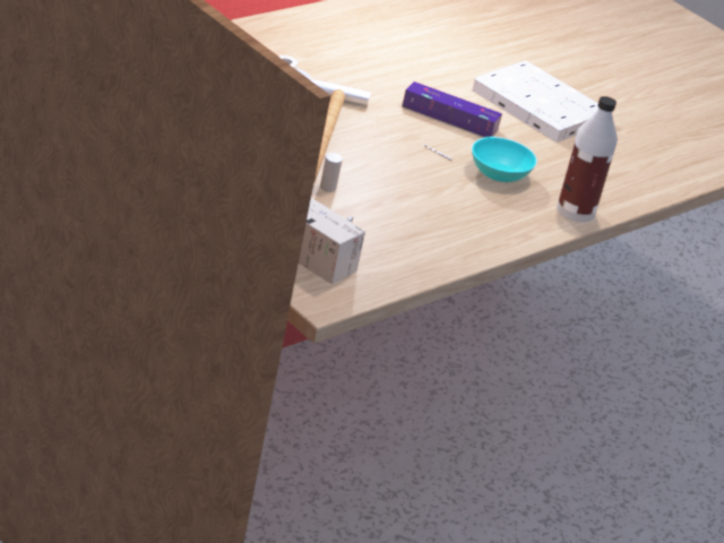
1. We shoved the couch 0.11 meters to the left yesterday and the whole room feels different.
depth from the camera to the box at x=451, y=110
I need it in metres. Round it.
Approx. 3.3 meters
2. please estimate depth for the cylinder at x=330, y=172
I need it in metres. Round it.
Approx. 3 meters
